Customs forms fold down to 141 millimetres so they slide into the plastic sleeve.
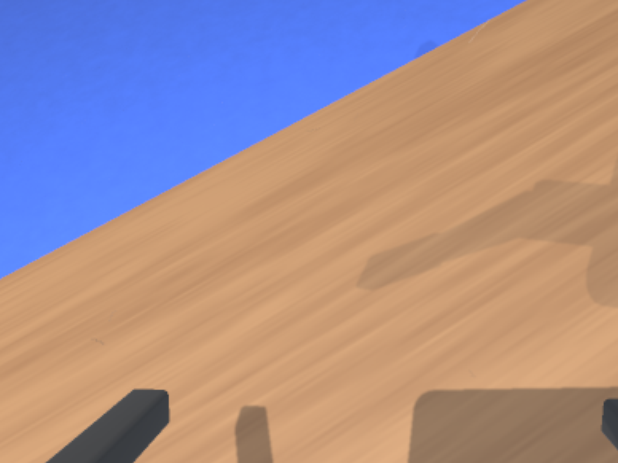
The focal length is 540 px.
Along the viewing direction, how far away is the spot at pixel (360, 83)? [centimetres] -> Roughly 158 cm.
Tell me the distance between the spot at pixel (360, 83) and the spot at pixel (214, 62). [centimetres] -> Roughly 54.8 cm.
